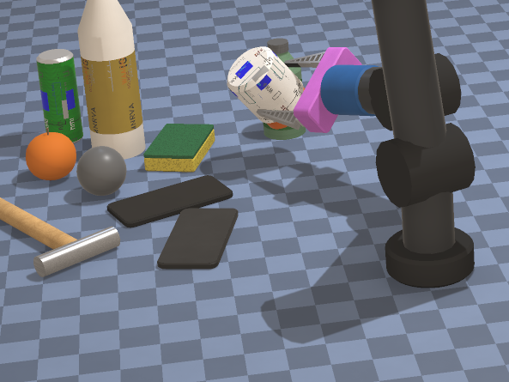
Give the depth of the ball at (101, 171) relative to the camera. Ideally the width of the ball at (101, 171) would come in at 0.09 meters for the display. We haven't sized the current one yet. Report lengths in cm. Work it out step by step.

Actual size ≈ 6.6 cm
Opposite edges: (76, 170), (126, 170)
Apparent size = 126 - 76 = 50 px
Focal length ≈ 1650 px
Distance = focal length × actual size / apparent size = 1650 × 6.6 / 50 = 217.8 cm
